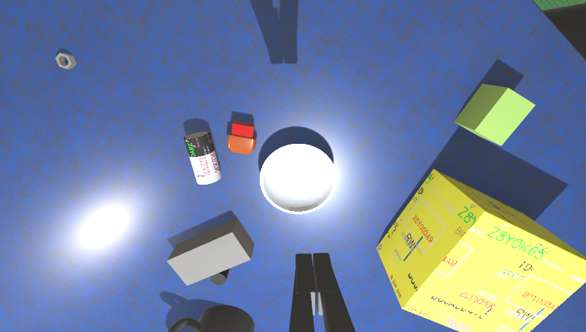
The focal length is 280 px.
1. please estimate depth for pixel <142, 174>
31.5 cm
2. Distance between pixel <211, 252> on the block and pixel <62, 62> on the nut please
23.9 cm
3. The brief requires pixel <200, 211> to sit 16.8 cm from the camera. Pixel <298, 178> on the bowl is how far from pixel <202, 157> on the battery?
10.3 cm
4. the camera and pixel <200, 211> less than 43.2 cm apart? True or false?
True
